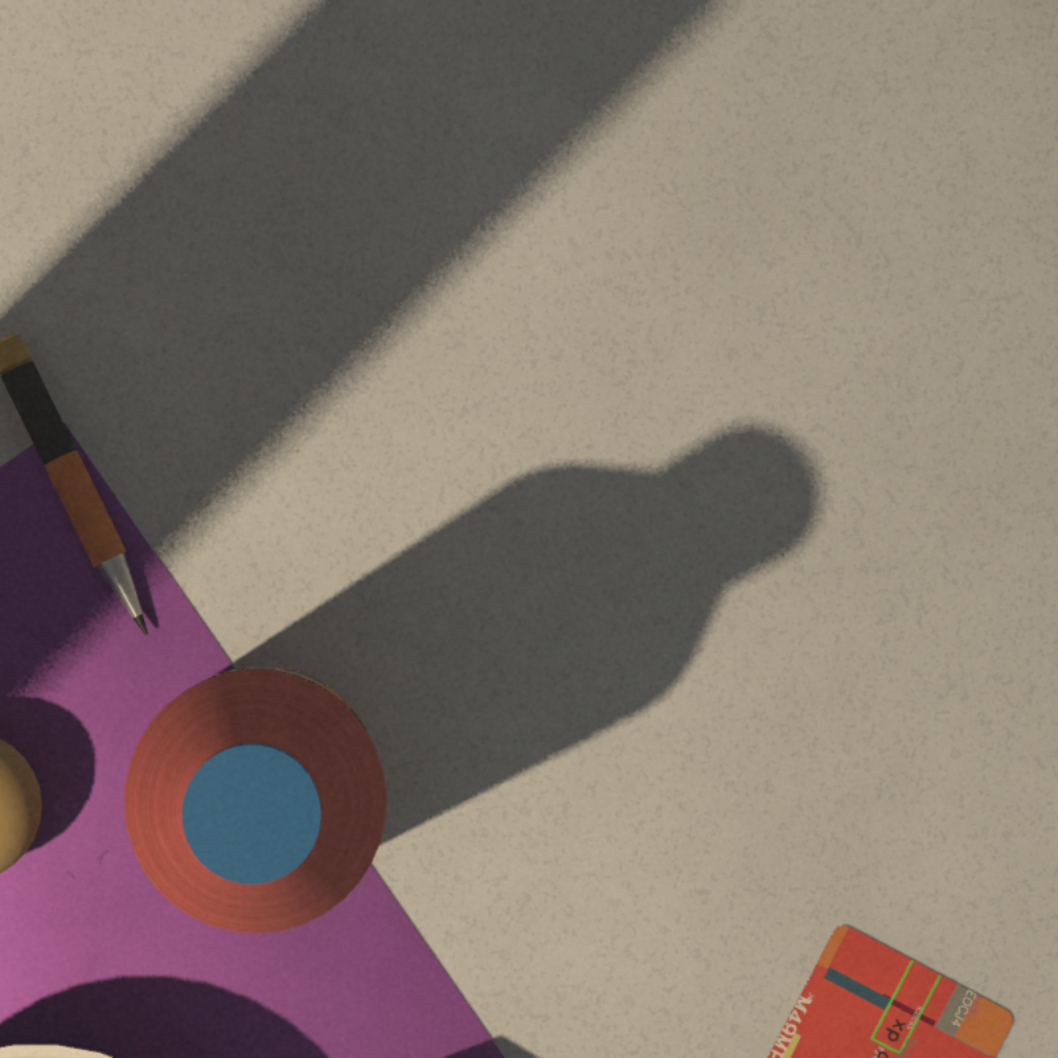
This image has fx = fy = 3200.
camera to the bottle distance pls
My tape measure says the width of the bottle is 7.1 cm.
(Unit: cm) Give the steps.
Actual size = 7.1 cm (your figure)
Endpoints: (138, 860), (372, 743)
Apparent size = sqrt((372 - 138)^2 + (860 - 743)^2) = 262 px
Distance = focal length * actual size / apparent size = 3200 * 7.1 / 262 = 86.7 cm
